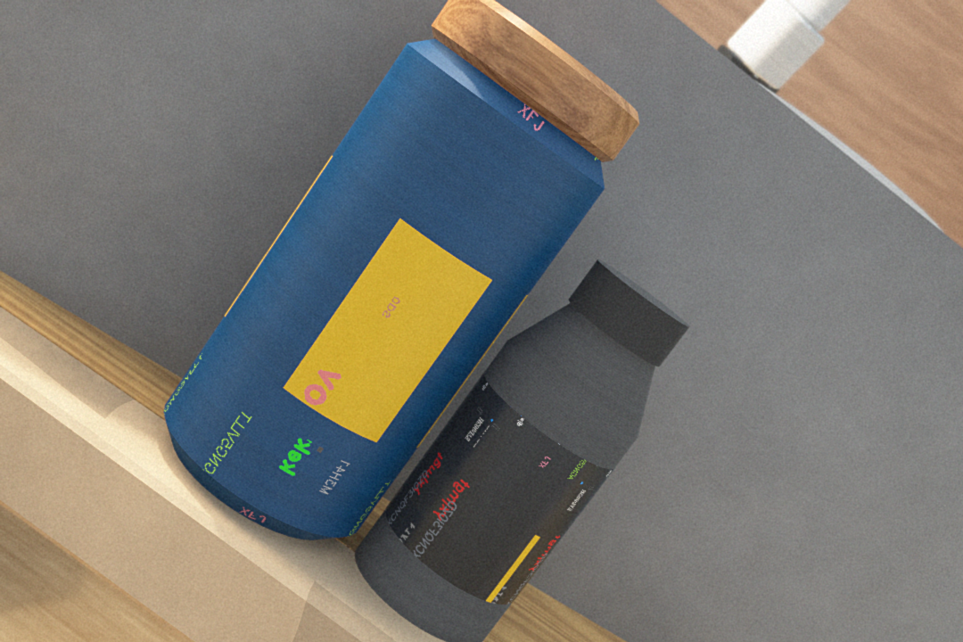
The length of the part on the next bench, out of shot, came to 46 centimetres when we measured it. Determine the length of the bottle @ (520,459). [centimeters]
Around 10.5 cm.

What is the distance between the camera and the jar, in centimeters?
Around 29.2 cm.

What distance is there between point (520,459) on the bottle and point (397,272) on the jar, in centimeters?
Around 5.7 cm.

